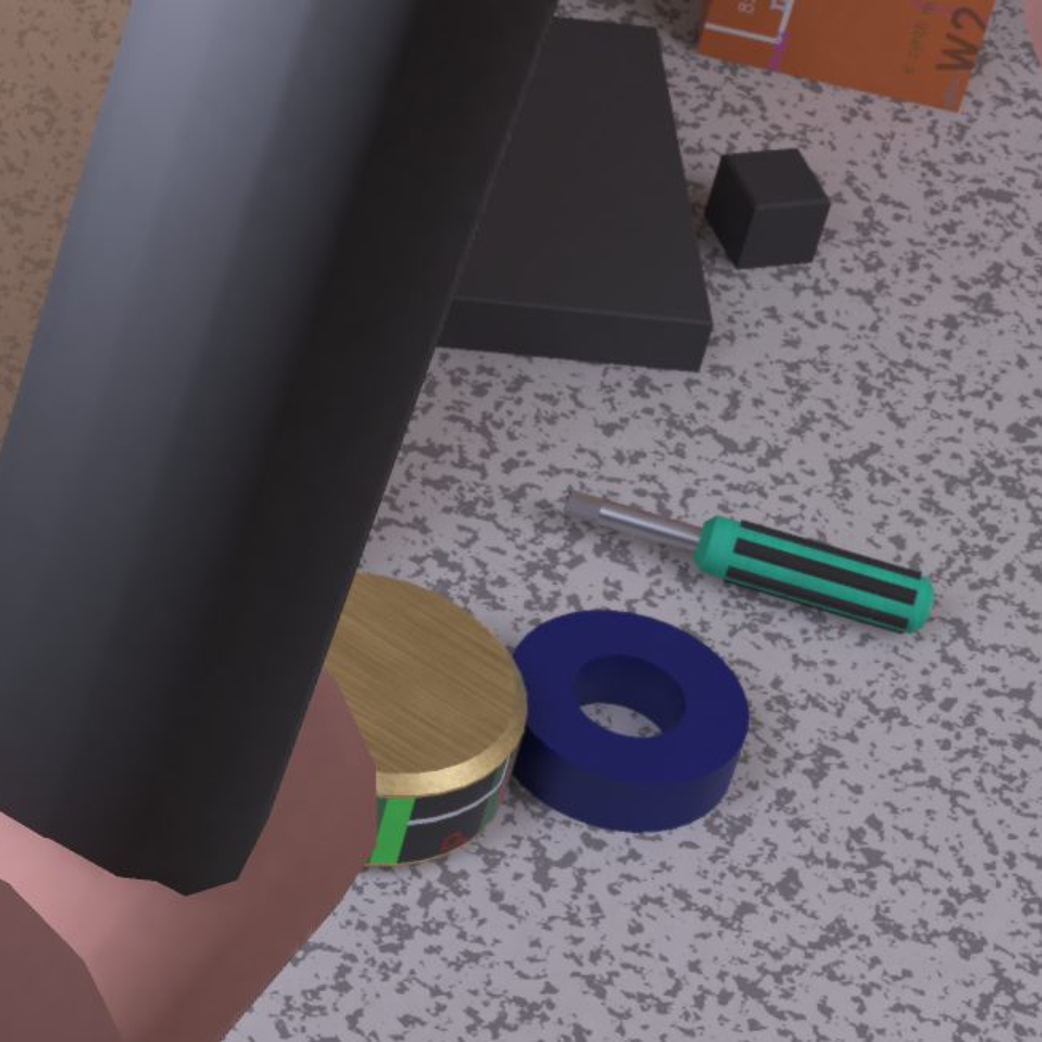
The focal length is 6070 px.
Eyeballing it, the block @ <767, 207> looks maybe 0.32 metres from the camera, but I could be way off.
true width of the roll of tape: 0.06 metres.
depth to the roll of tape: 1.68 metres.
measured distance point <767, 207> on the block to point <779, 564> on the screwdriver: 0.15 metres.
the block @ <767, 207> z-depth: 1.82 metres.
